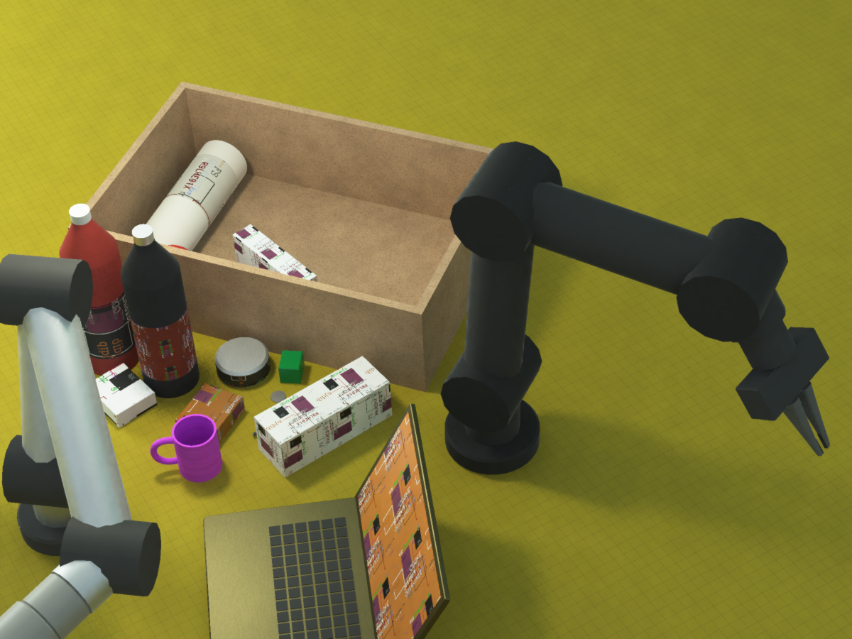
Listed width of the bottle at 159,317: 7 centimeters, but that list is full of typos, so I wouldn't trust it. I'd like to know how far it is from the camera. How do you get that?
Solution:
Actual size ≈ 8.5 cm
Edges: (129, 316), (186, 305)
Size in the image = √((186 - 129)² + (316 - 305)²) = 58 px
Focal length ≈ 1720 px
Distance from the camera = focal length · actual size / size in the image = 1720 · 8.5 / 58 = 252.1 cm
